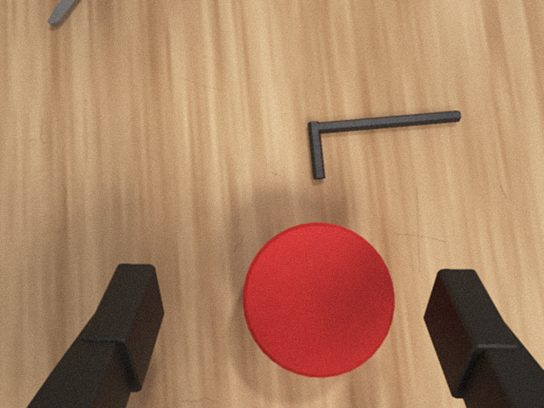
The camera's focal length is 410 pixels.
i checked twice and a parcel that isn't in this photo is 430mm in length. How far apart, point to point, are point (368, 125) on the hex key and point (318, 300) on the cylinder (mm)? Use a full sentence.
In the real scene, point (368, 125) on the hex key and point (318, 300) on the cylinder are separated by 76mm, point to point.

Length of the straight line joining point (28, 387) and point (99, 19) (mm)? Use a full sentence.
Measured point to point, point (28, 387) and point (99, 19) are 151mm apart.

